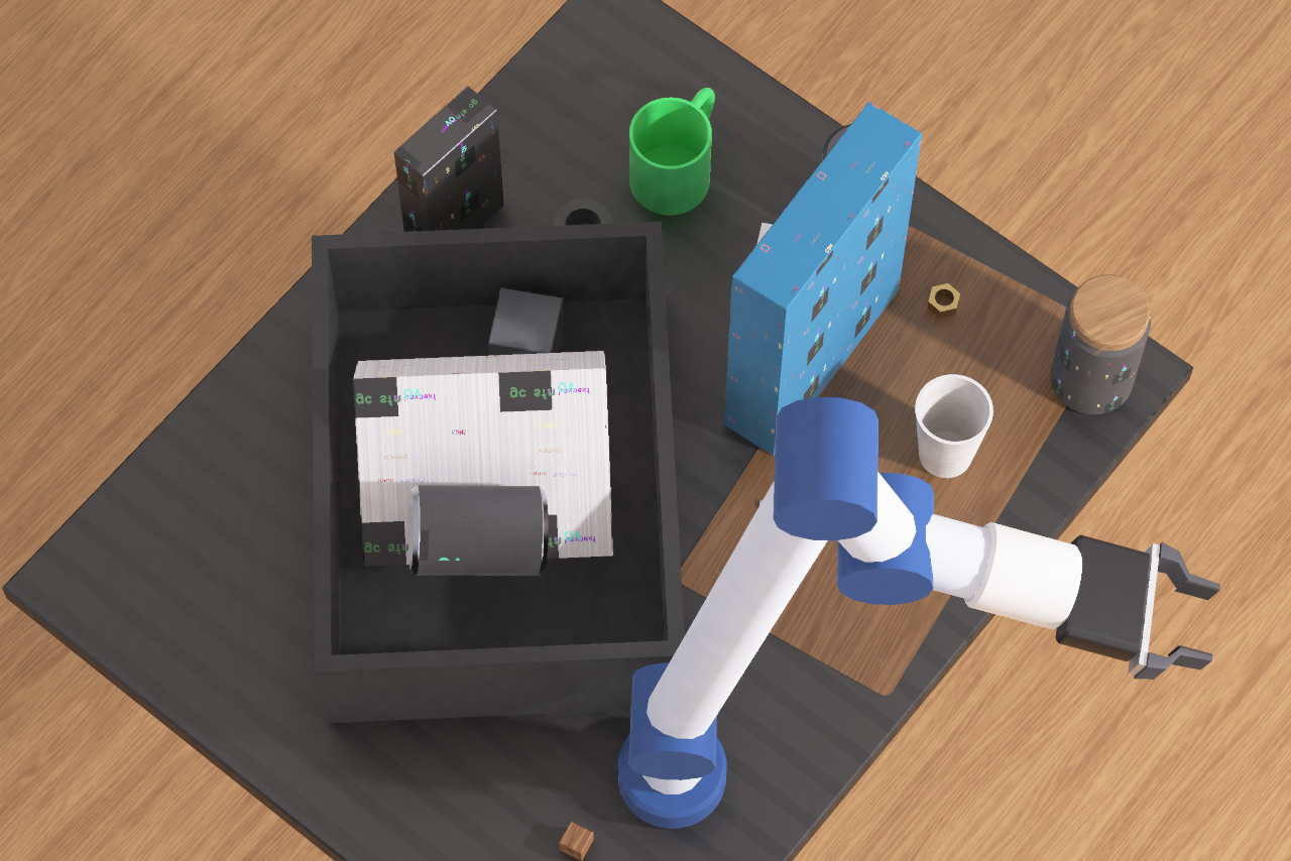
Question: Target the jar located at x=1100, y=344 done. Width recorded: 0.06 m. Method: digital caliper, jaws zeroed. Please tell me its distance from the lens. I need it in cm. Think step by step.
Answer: True size: about 6.0 cm (your figure)
Endpoints: (1060, 332), (1141, 356)
Apparent size = sqrt((1141 - 1060)^2 + (356 - 332)^2) = 84 px
Focal length: about 3420 px
Depth = focal length * true size / apparent size = 3420 * 6.0 / 84 = 244.3 cm
